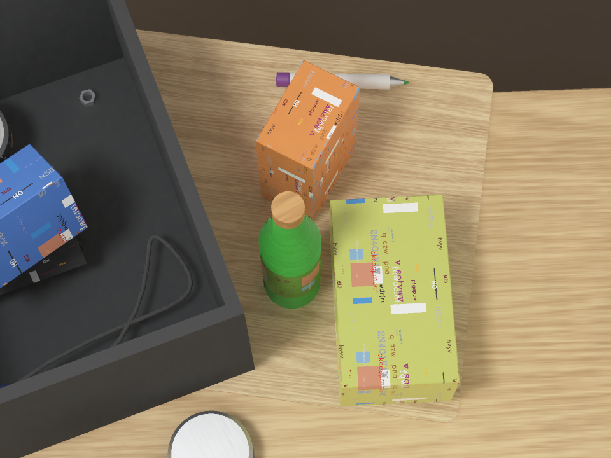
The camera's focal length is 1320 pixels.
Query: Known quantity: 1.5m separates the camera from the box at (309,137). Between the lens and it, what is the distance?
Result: 1.5m.
